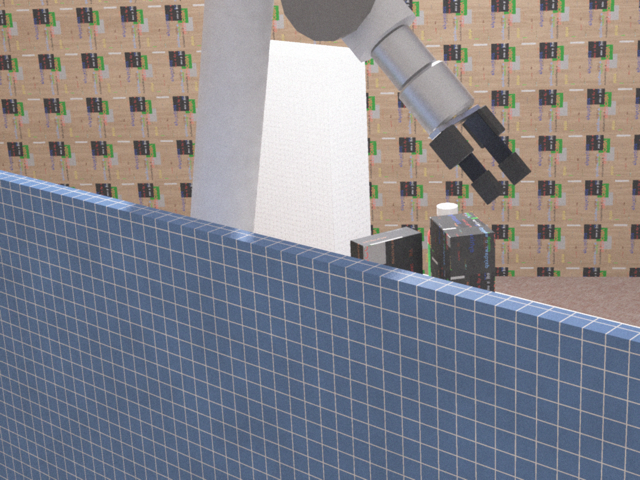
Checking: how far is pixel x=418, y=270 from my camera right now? 1.58 m
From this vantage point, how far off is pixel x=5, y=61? 4.14 m
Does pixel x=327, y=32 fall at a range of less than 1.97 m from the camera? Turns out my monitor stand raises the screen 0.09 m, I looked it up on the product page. Yes
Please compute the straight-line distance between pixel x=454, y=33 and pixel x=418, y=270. 2.44 m
